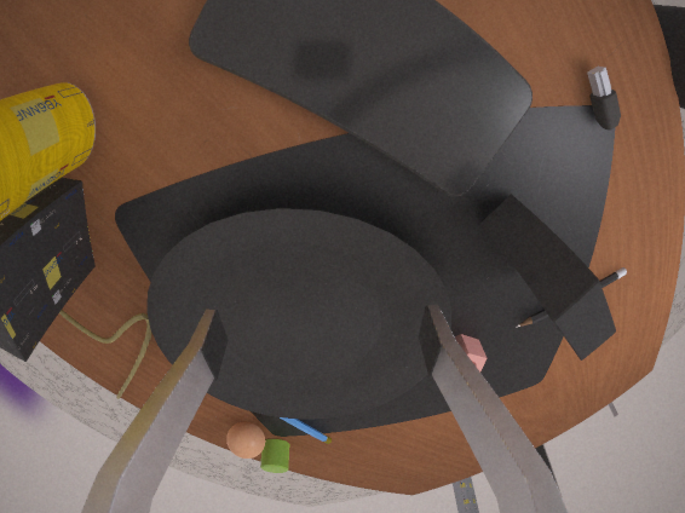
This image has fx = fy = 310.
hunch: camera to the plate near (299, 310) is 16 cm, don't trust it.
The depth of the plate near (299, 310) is 20 cm.
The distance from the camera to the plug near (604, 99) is 12 cm.
